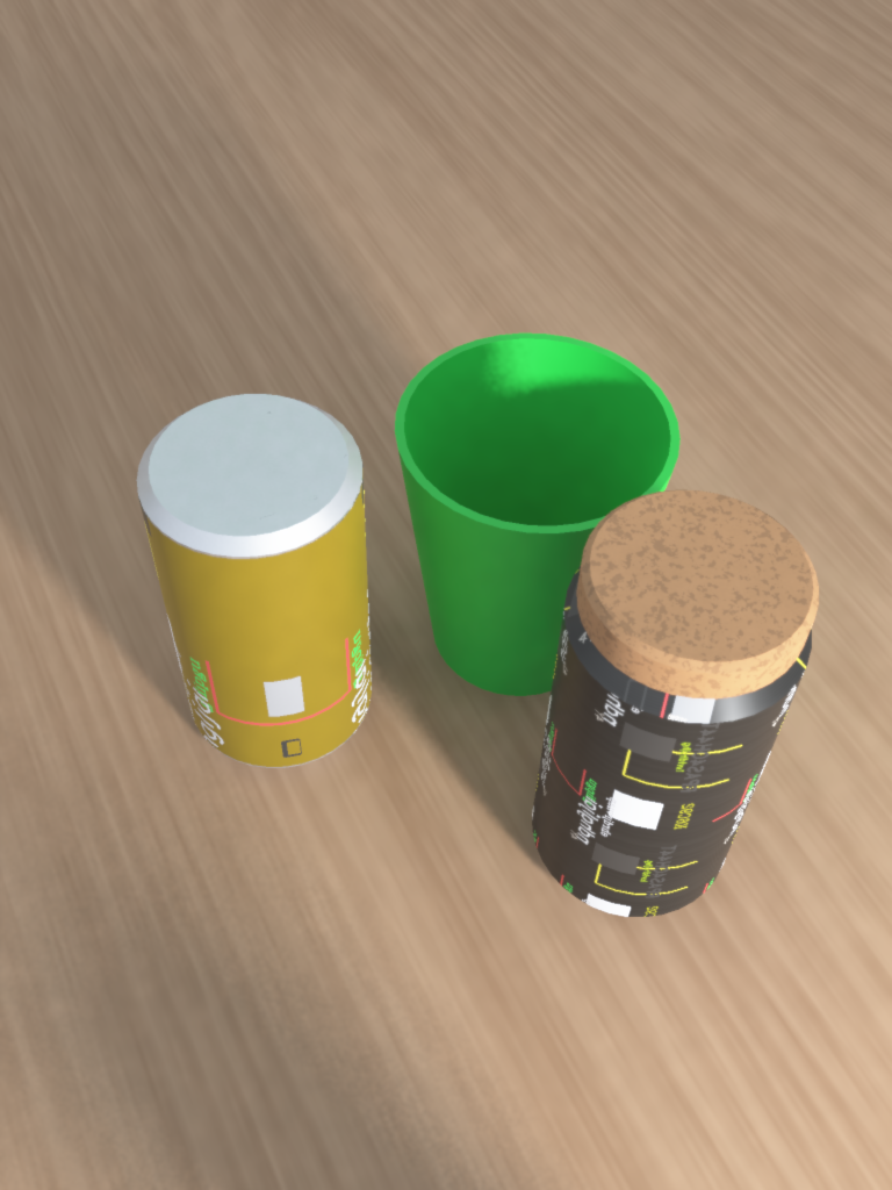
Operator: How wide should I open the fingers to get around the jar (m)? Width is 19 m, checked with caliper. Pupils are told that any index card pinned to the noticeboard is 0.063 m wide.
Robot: 19 m can't be right. It looks like about 0.063 m.
